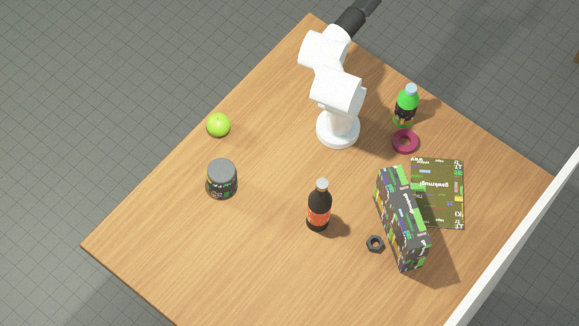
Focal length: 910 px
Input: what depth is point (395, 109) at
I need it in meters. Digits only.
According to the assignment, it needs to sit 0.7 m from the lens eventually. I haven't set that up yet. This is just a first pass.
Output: 2.46
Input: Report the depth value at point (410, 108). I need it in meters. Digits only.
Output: 2.42
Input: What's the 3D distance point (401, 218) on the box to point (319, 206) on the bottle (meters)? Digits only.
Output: 0.2
